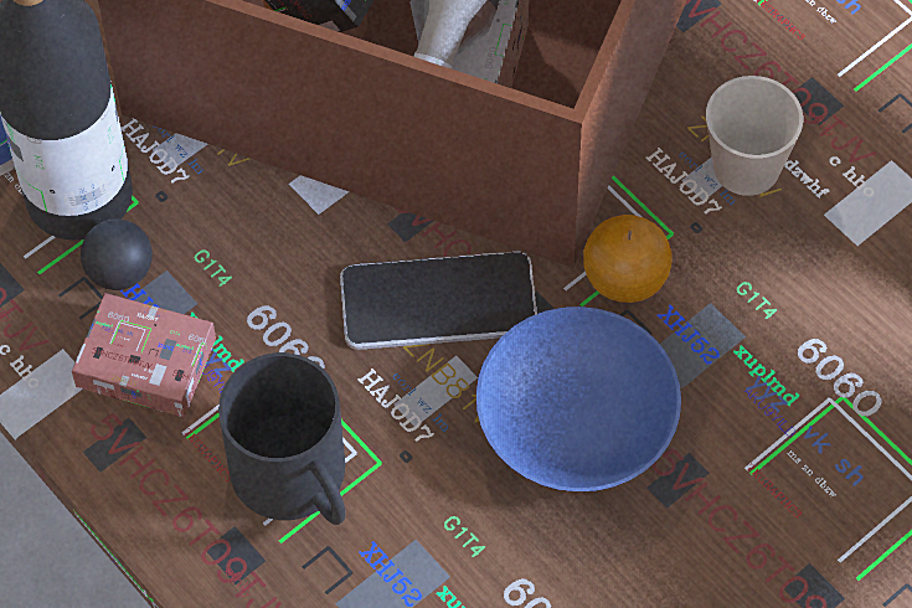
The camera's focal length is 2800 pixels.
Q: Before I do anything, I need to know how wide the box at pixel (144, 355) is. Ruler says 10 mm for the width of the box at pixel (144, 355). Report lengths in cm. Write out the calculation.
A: 10 mm can't be right, so I'll go by the picture.
Depth ~ 217.9 cm
Endpoints: (86, 338), (202, 371)
Span in the image = sqrt((202 - 86)**2 + (371 - 338)**2) = 121 px
Real span = depth * span in the image / focal length = 217.9 * 121 / 2800 = 9.4 cm
